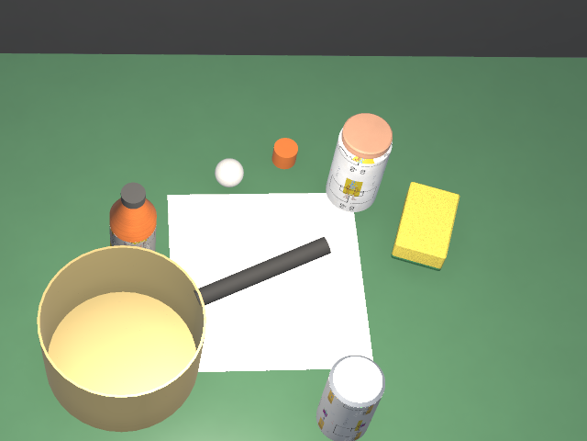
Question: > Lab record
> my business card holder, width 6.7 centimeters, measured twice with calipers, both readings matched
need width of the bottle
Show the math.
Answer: Depth ≈ 150.8 cm
Edge pixels: (109, 215), (156, 217)
Size in the image = √((156 − 109)² + (217 − 215)²) = 47 px
Focal length ≈ 1220 px
Real size = depth × size in the image / focal length = 150.8 × 47 / 1220 = 5.8 cm
